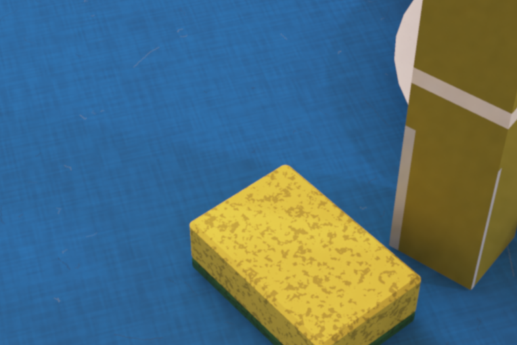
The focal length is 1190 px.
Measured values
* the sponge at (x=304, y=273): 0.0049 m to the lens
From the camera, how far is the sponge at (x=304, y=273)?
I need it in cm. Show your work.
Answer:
0.0049 m can't be right, so I'll go by the picture.
Physical size ≈ 9.2 cm
Edges: (230, 197), (380, 343)
Size in pixels = √((380 − 230)² + (343 − 197)²) = 209 px
Depth = focal length × physical size ÷ size in pixels = 1190 × 9.2 ÷ 209 = 52.4 cm
